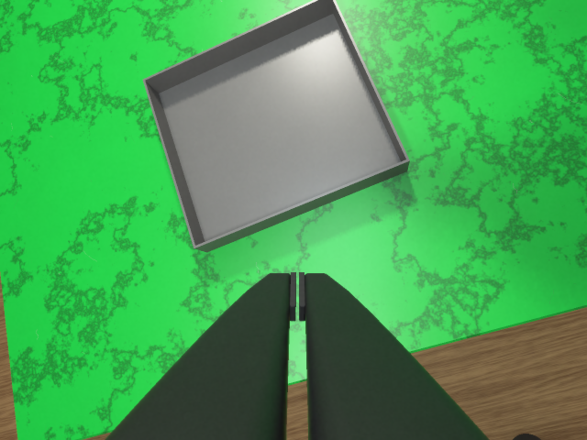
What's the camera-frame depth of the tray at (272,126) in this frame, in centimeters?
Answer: 43.3 centimetres.
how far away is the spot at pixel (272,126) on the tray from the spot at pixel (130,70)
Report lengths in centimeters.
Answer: 18.9 centimetres.
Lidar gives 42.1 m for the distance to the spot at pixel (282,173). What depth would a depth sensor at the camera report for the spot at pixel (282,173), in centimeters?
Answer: 42.1 m can't be right. It looks like about 42.1 centimetres.
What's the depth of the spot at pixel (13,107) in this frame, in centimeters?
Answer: 50.6 centimetres.
